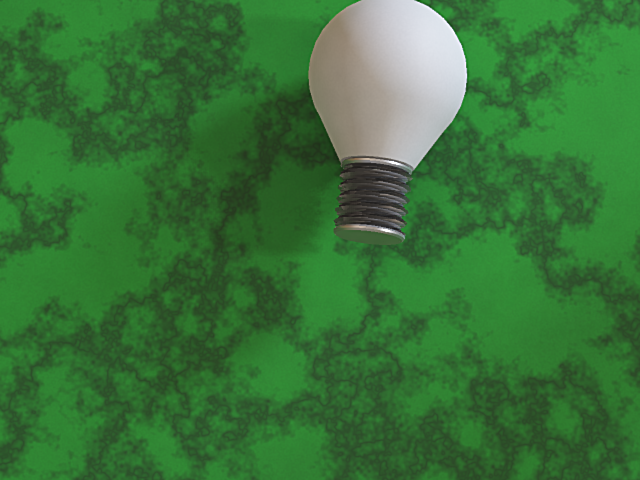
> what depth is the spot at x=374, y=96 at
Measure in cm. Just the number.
62.1
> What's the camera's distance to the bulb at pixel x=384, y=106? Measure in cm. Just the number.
62.2
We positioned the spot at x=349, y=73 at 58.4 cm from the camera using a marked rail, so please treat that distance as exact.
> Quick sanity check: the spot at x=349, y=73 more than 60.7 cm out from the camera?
No.
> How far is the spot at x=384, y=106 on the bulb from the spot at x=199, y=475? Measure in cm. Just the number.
13.8
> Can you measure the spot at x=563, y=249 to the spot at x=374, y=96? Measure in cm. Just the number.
9.1
